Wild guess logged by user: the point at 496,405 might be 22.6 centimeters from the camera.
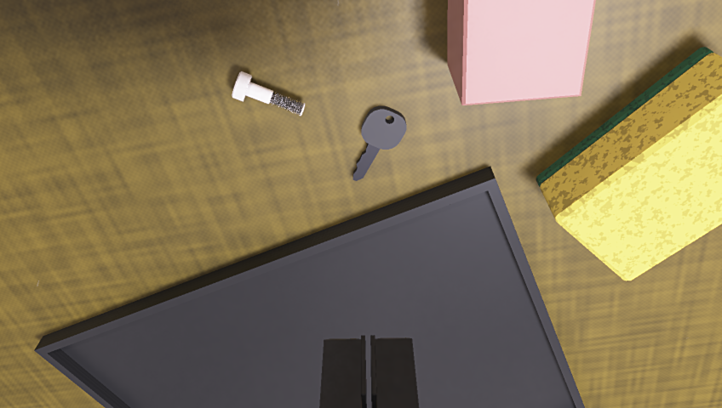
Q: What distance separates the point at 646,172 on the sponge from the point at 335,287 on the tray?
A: about 16.1 centimeters
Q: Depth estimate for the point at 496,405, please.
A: about 35.6 centimeters
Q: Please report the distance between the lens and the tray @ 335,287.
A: about 29.5 centimeters
